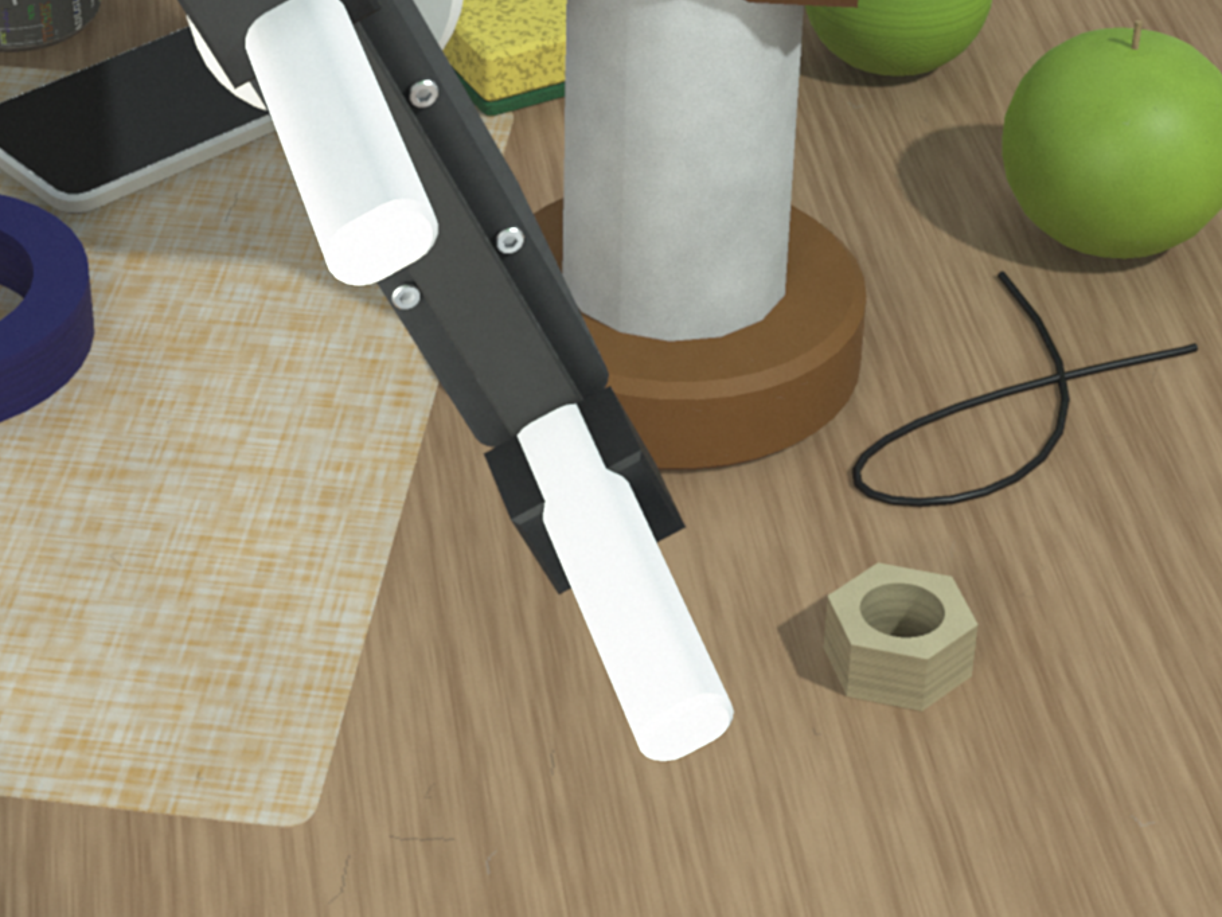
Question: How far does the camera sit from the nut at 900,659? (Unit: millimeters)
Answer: Approximately 903 mm

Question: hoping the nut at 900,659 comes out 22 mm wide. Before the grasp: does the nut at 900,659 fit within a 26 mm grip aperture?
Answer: No

